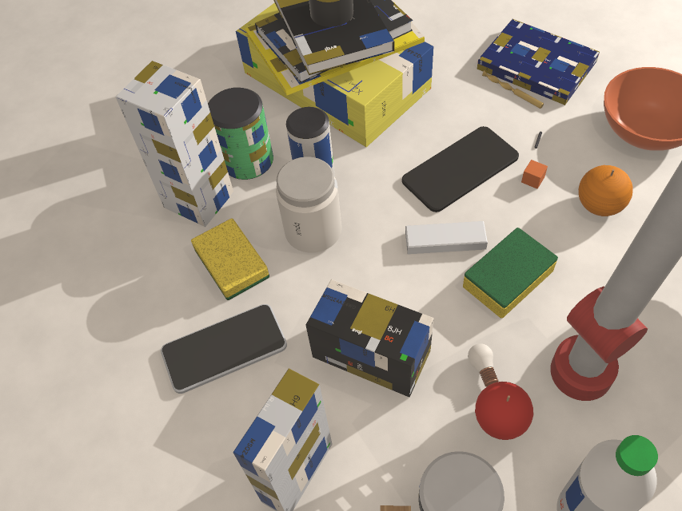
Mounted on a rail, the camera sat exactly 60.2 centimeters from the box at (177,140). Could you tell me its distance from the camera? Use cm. 60.2
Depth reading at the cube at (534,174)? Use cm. 68.9
